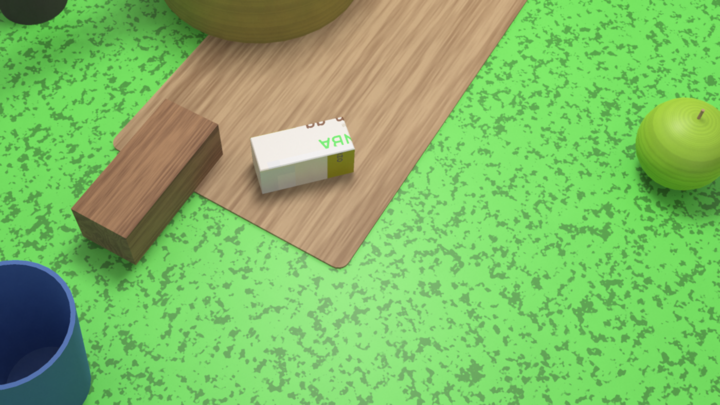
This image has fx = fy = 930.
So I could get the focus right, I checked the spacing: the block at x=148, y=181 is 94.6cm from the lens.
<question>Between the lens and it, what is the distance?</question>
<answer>94.6cm.</answer>
